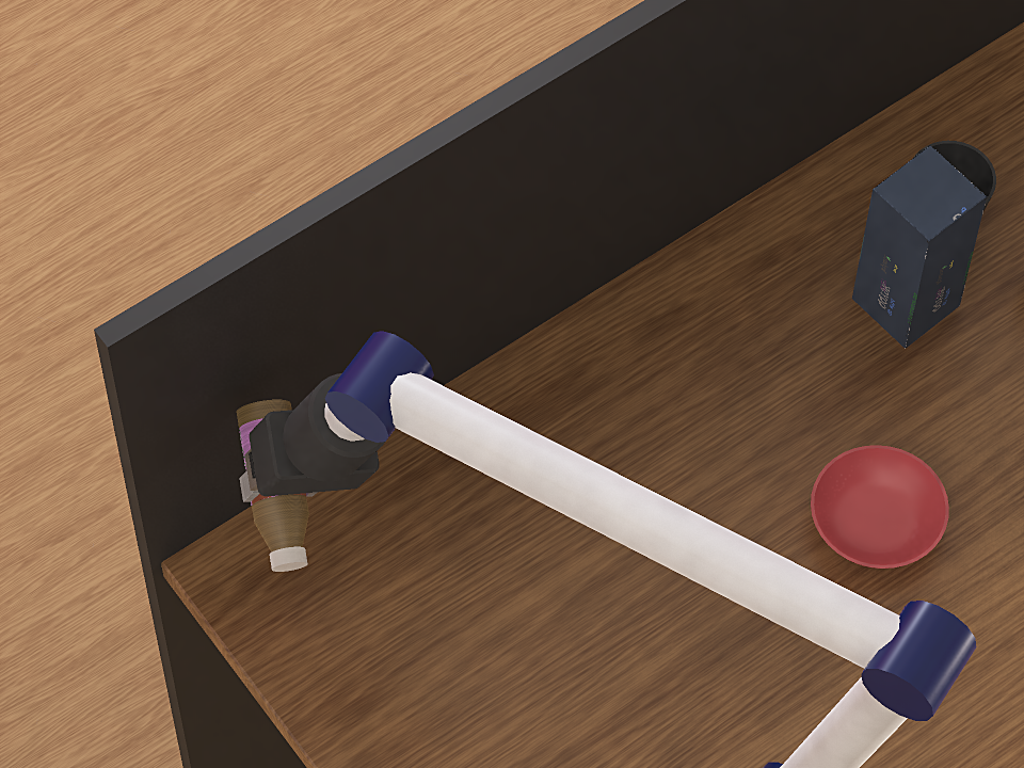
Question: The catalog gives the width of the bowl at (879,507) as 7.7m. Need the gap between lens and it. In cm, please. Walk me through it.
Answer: 7.7m can't be right, so I'll go by the picture.
Physical size ≈ 12.2 cm
Edge pixels: (811, 506), (948, 506)
Apparent size = 948 - 811 = 137 px
Focal length ≈ 3310 px
Depth = focal length · physical size / apparent size = 3310 · 12.2 / 137 = 294.8 cm
